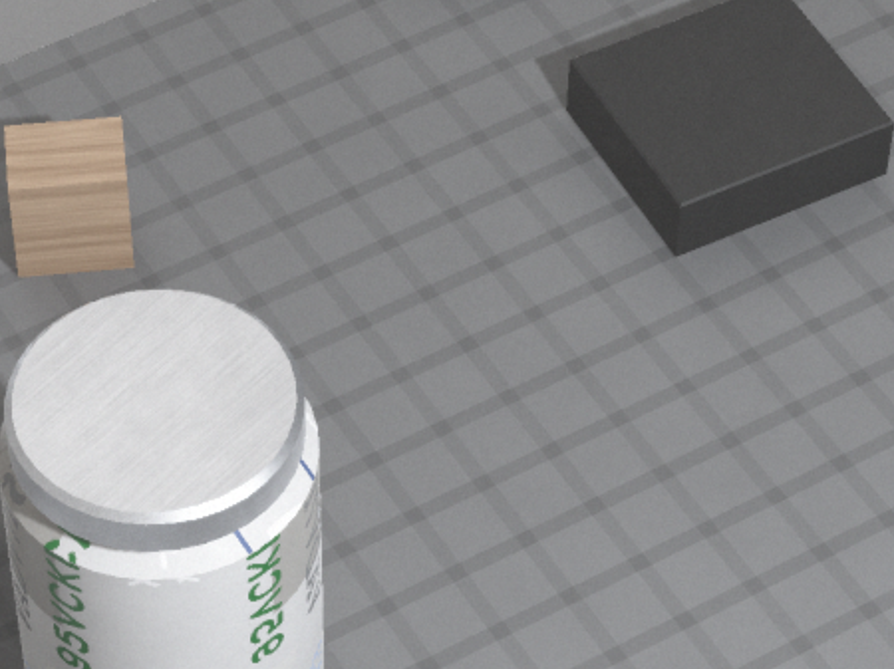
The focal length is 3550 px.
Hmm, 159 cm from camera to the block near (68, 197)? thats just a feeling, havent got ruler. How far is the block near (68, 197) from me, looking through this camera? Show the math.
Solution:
Actual size ~ 3.4 cm
Edges: (11, 201), (126, 192)
Size in pixels = sqrt((126 - 11)**2 + (201 - 192)**2) = 115 px
Distance from the camera = focal length * actual size / size in pixels = 3550 * 3.4 / 115 = 105.0 cm
